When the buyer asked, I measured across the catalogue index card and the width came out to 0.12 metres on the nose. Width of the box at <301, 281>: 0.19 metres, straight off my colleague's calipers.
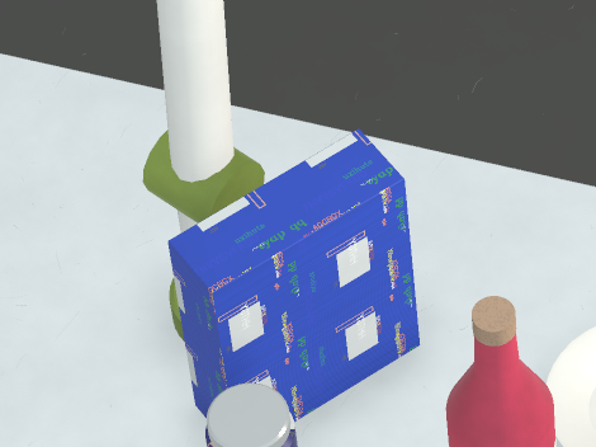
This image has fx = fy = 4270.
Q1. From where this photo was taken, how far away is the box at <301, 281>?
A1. about 3.06 metres

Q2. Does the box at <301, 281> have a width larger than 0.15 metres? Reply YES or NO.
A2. YES

